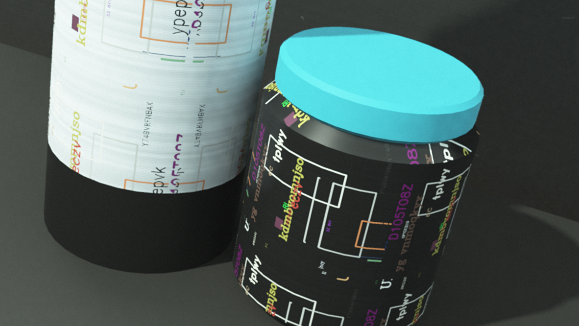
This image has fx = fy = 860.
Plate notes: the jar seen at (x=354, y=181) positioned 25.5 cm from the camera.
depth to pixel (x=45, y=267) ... 29.4 cm
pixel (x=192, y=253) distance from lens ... 30.6 cm
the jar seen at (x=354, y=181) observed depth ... 25.5 cm
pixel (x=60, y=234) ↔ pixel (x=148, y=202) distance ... 4.1 cm
